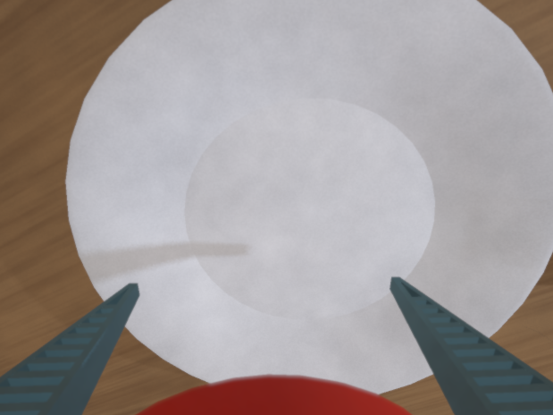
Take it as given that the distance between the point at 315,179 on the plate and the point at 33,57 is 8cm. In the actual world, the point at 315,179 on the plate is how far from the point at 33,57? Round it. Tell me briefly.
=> According to the information above, 8cm.
